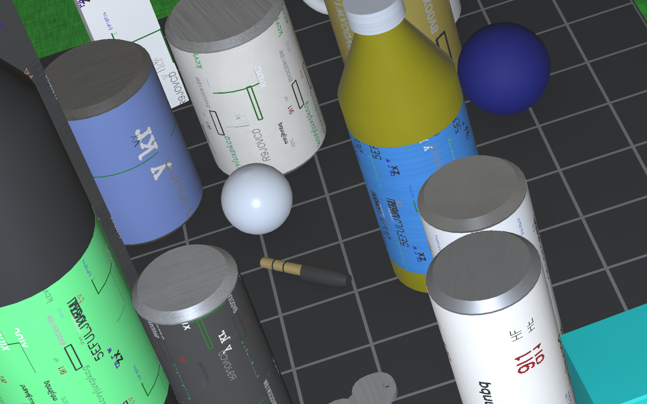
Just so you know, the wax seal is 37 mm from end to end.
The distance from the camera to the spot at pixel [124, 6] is 1111 mm.
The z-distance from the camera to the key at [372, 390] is 925 mm.
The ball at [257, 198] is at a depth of 1018 mm.
